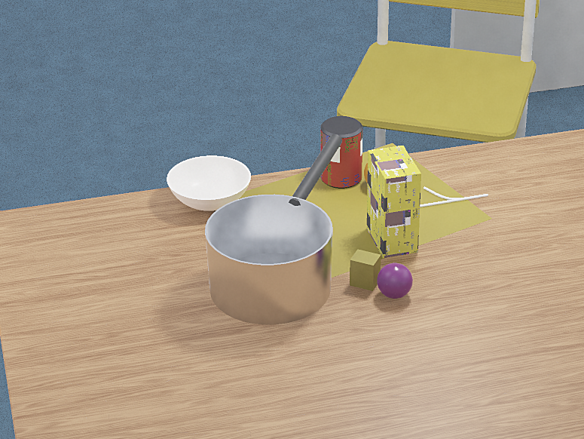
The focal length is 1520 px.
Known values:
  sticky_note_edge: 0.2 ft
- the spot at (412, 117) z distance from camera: 12 ft.
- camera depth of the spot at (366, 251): 8 ft.
